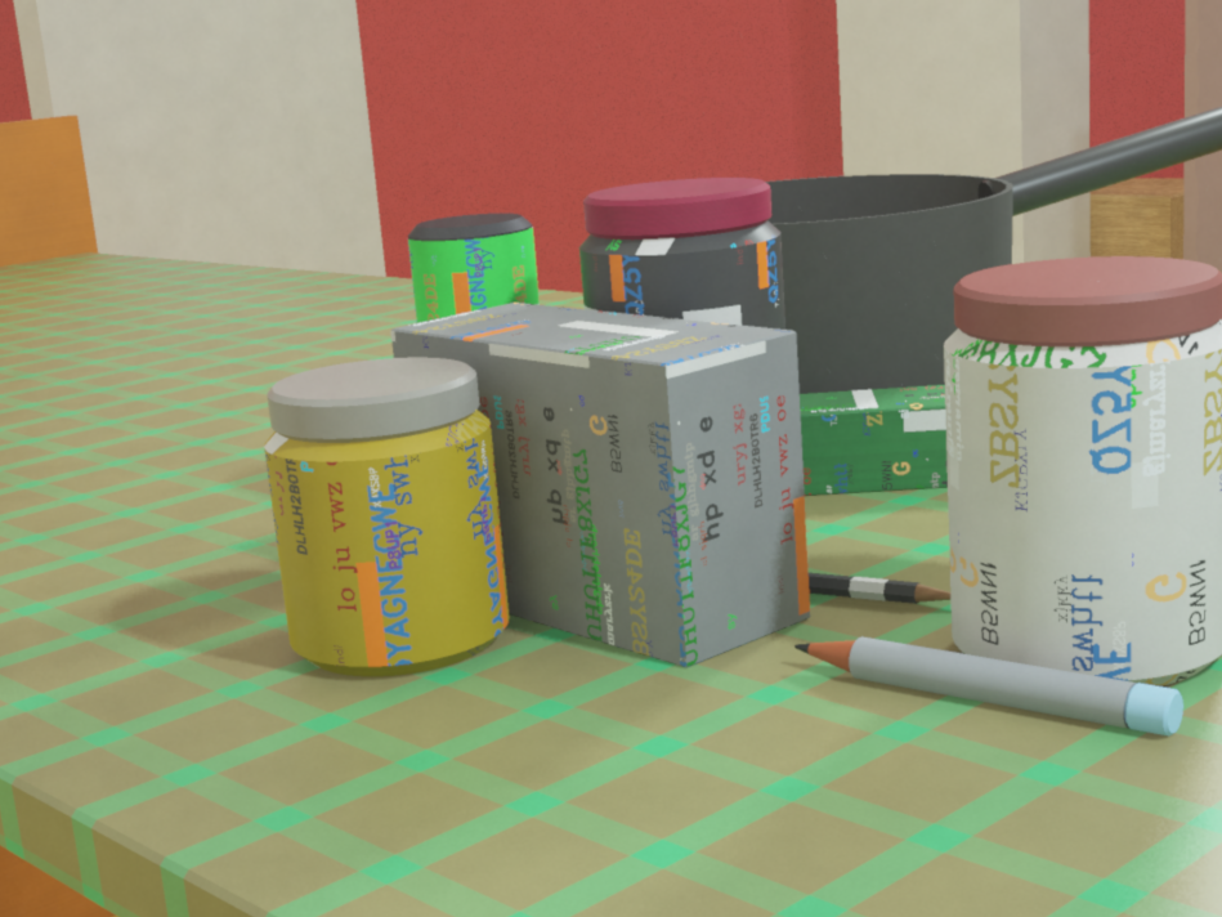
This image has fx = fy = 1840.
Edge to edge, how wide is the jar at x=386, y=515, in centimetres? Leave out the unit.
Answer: 7.7
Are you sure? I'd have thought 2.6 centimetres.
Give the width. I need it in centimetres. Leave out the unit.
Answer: 7.7
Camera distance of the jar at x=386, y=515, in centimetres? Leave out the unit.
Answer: 61.5
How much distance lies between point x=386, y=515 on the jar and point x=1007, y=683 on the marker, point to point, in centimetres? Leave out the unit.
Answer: 20.9
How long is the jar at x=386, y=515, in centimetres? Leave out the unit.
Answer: 11.3
